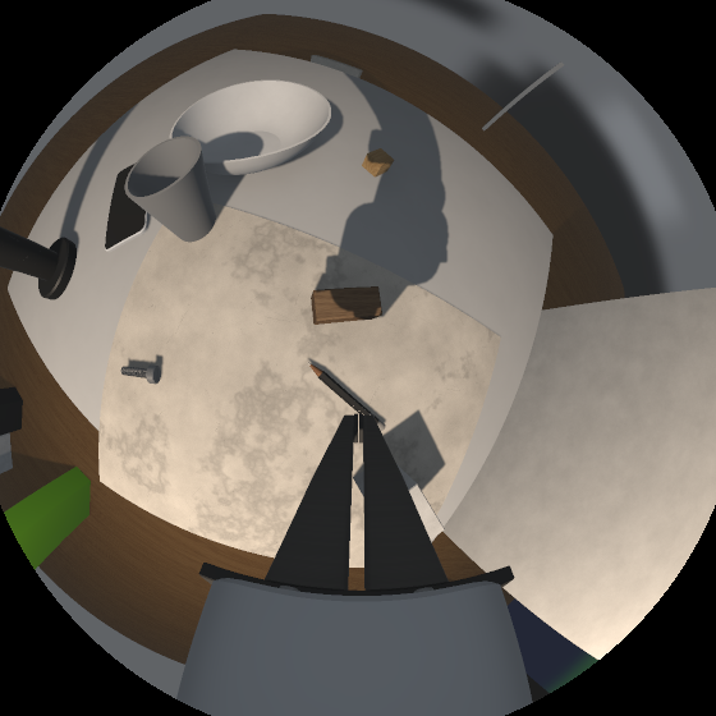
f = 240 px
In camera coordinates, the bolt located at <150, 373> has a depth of 17 centimetres.
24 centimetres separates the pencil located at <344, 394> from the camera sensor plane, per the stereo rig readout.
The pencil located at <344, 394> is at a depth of 24 centimetres.
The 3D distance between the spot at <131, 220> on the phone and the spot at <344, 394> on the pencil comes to 34 centimetres.
